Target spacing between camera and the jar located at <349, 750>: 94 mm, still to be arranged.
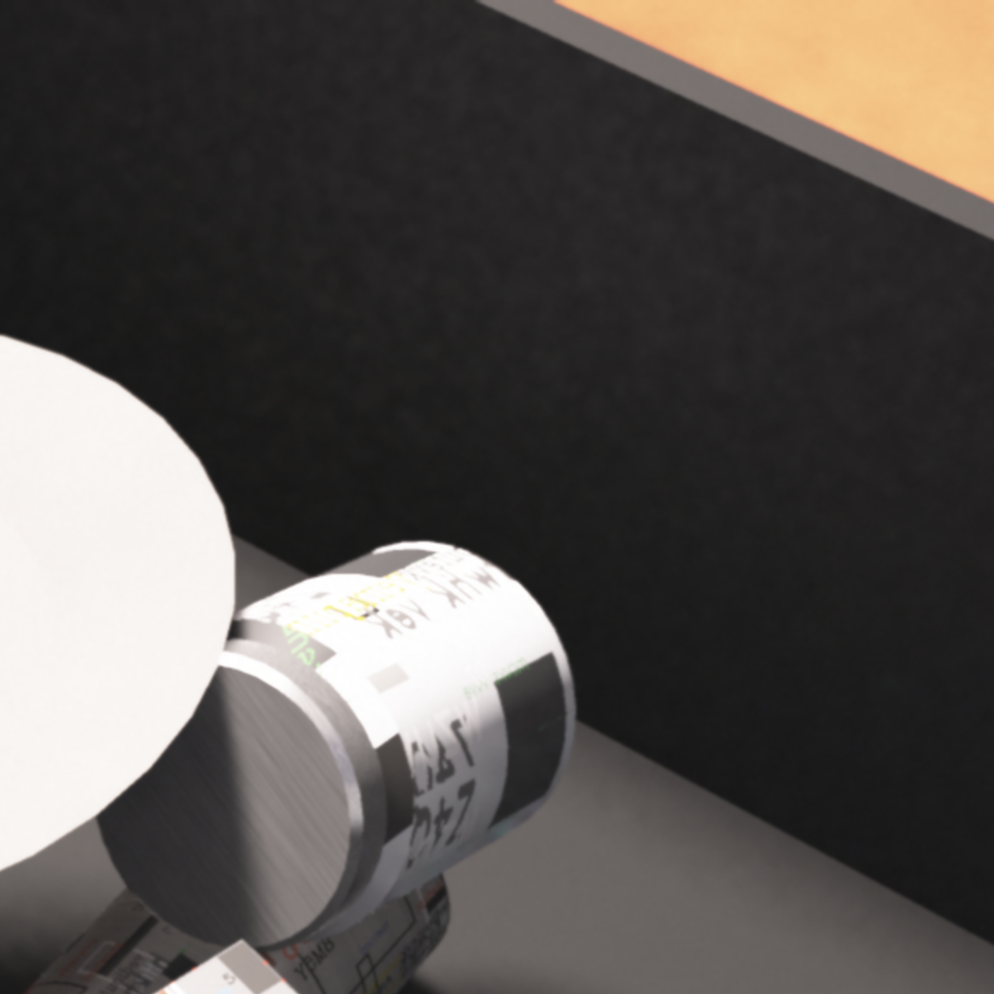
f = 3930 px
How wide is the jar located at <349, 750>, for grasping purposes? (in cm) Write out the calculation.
Depth: about 86.0 cm
Endpoints: (249, 607), (417, 886)
Size in pixels = sqrt((417 - 249)^2 + (886 - 607)^2) = 326 px
Physical size = depth * size in pixels / focal length = 86.0 * 326 / 3930 = 7.1 cm
